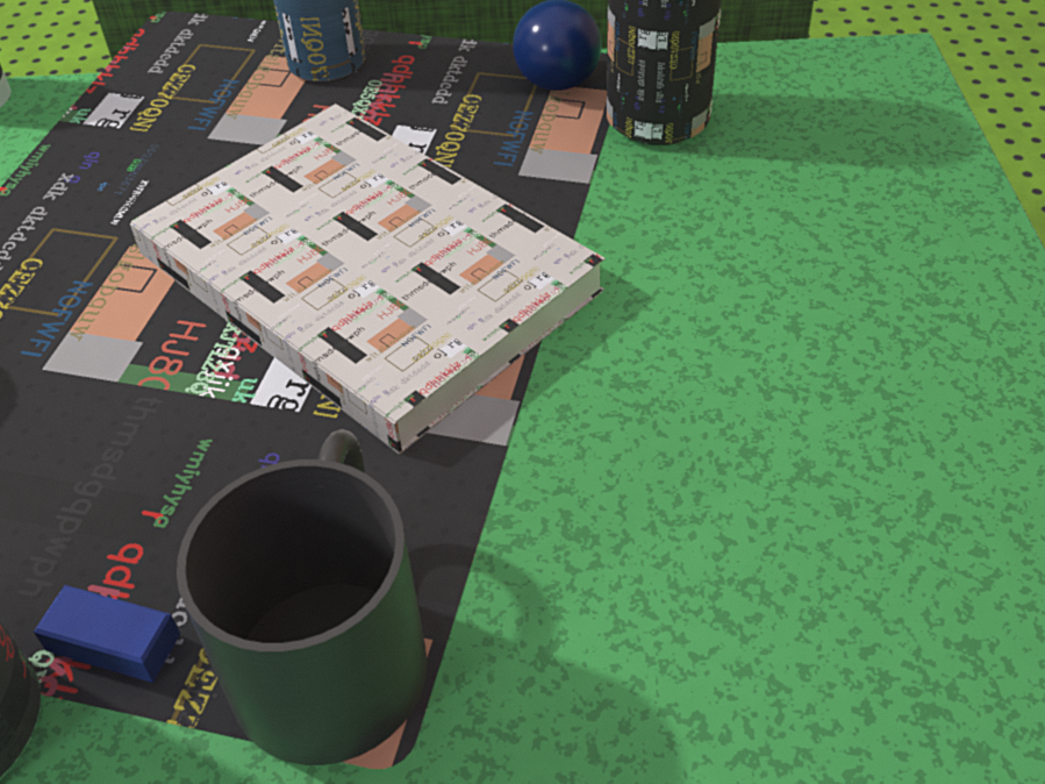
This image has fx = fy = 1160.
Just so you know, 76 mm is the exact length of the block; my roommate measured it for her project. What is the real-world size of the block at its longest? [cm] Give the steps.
Physical span ≈ 7.6 cm, as given
Answer: 7.6 cm
